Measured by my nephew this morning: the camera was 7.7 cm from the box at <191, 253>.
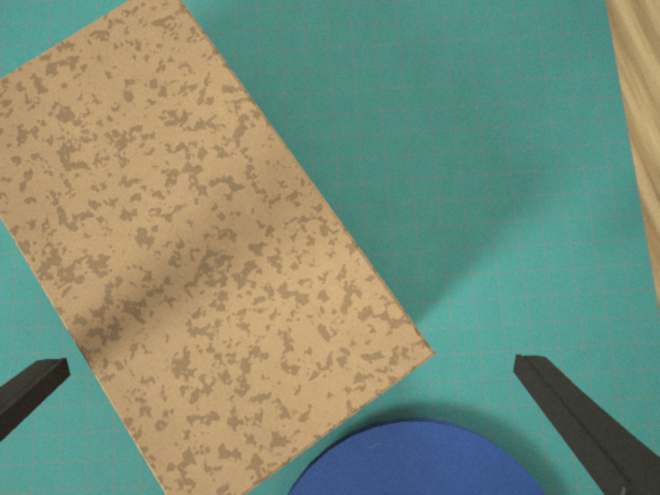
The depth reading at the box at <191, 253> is 7.7 cm.
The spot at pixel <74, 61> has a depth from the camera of 8.3 cm.
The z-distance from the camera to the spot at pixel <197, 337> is 7.5 cm.
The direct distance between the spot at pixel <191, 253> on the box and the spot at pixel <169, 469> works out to 4 cm.
